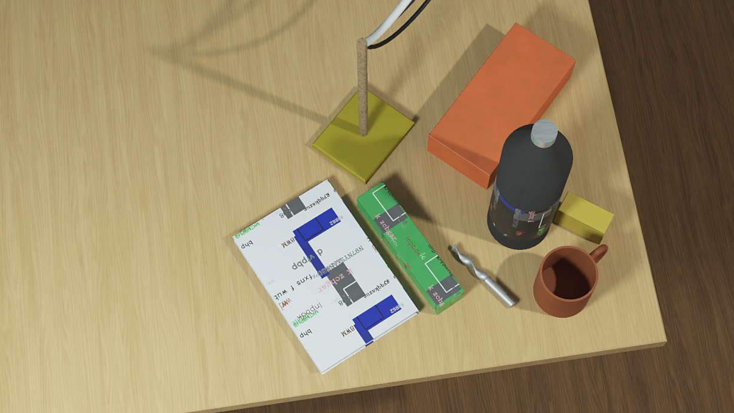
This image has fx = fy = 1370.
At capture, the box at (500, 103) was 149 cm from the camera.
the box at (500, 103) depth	149 cm
